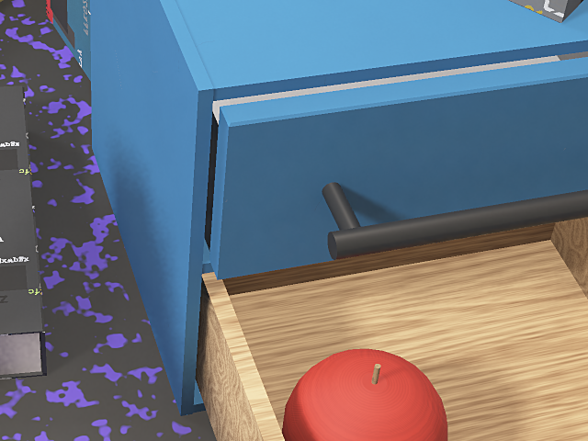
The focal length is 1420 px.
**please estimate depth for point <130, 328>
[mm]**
684 mm.

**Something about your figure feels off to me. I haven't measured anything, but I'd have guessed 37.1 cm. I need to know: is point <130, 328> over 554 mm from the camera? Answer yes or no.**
Yes.

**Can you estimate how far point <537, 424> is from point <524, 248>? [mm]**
116 mm.

